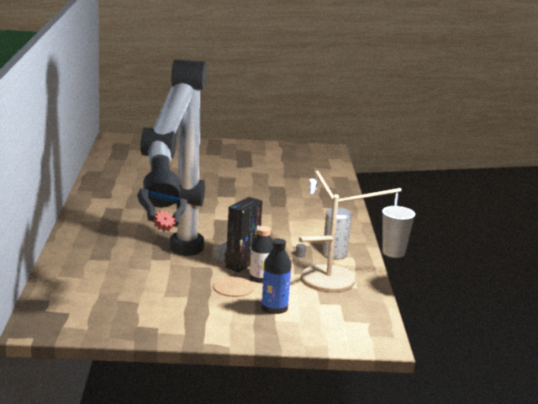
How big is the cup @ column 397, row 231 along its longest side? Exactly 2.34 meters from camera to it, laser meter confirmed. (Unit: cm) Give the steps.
Distance ≈ 234.0 cm (as stated)
Opposite edges: (398, 207), (398, 257)
Span in pixels = 257 − 207 = 50 px
Focal length ≈ 940 px
Physical span = distance × span in pixels / focal length = 234.0 × 50 / 940 = 12.4 cm
